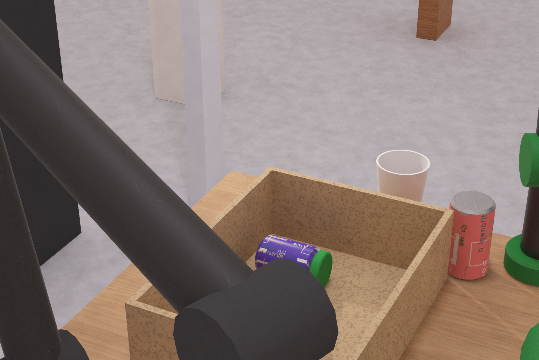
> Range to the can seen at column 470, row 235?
1.39 m
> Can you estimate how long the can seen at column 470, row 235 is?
0.13 m
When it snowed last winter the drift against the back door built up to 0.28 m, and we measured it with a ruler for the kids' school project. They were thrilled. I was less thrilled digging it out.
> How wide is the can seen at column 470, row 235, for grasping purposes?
0.06 m
